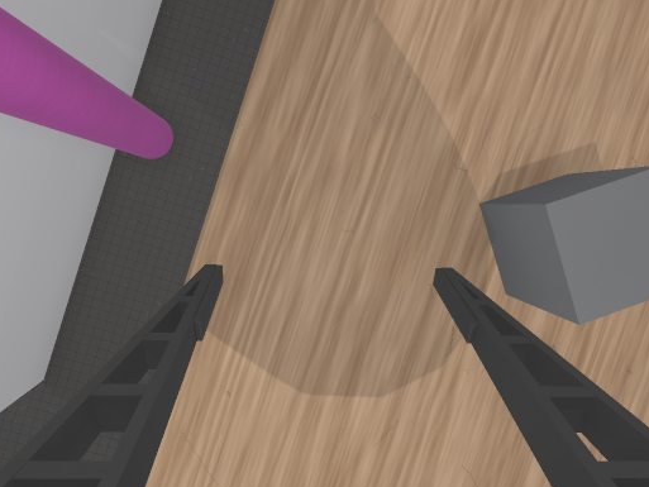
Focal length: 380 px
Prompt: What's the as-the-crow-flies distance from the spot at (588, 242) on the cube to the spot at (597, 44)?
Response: 4.5 inches.

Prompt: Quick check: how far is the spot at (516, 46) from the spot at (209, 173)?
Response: 26.9 inches.

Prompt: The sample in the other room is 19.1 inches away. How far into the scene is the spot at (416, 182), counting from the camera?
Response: 7.4 inches.

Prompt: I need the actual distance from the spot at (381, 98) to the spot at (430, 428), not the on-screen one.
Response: 6.6 inches.

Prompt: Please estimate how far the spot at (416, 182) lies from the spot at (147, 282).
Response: 29.2 inches.

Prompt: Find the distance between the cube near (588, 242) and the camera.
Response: 5.8 inches.

